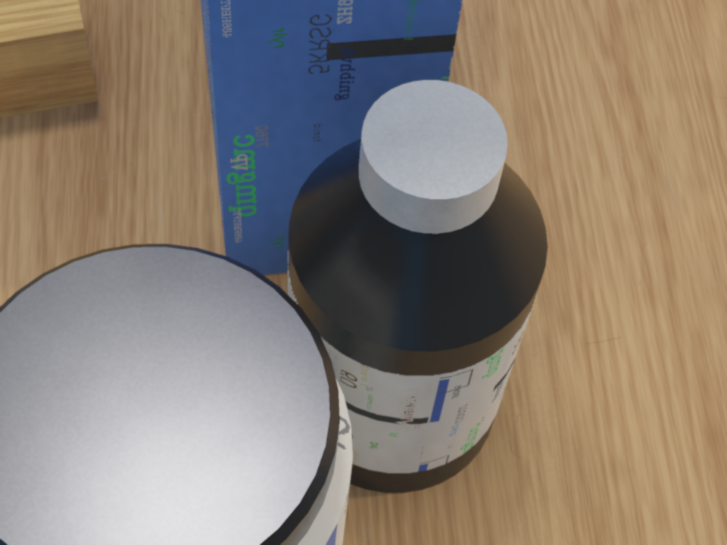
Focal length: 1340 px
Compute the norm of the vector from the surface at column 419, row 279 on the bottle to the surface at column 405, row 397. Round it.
4cm
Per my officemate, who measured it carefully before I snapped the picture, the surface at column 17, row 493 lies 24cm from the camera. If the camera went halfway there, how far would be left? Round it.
12cm
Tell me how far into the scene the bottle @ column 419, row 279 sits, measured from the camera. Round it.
28cm
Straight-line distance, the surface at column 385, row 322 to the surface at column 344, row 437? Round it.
3cm
